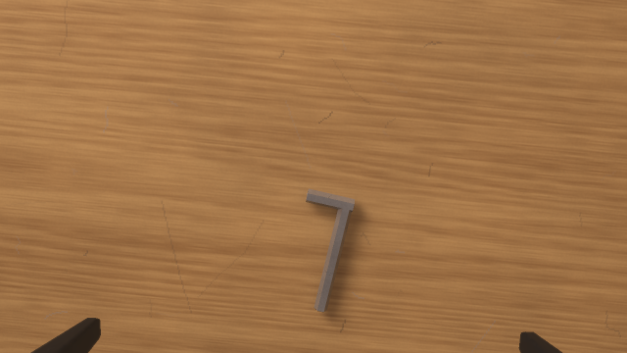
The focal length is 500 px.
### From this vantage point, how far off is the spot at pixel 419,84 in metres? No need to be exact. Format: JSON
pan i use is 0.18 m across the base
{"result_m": 0.19}

